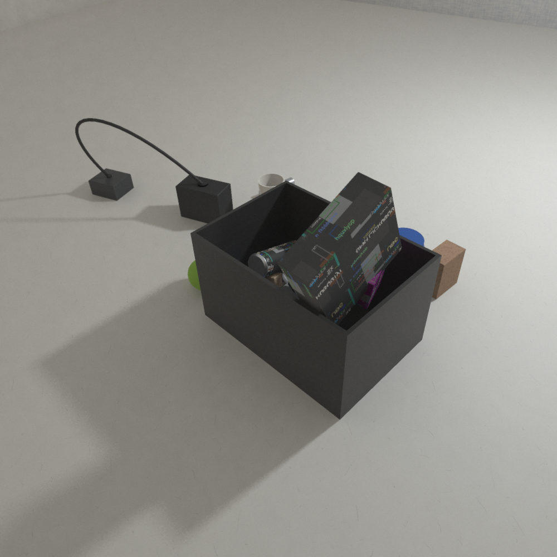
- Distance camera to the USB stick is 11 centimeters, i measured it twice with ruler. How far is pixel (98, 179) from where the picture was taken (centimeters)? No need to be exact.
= 146
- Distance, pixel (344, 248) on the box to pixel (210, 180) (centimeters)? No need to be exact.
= 70
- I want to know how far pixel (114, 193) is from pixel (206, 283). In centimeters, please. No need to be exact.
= 59
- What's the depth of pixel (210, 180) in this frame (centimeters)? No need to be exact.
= 134
